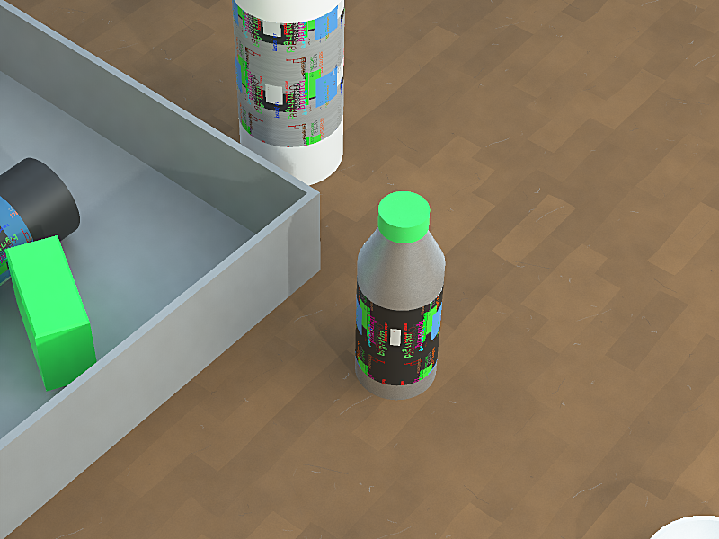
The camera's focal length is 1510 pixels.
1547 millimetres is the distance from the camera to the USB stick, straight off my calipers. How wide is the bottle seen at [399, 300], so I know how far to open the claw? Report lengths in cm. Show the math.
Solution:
Distance ≈ 91.4 cm
Edge pixels: (357, 292), (441, 298)
Span in the image = √((441 − 357)² + (298 − 292)²) = 84 px
True span = distance × span in the image ÷ focal length = 91.4 × 84 ÷ 1510 = 5.1 cm
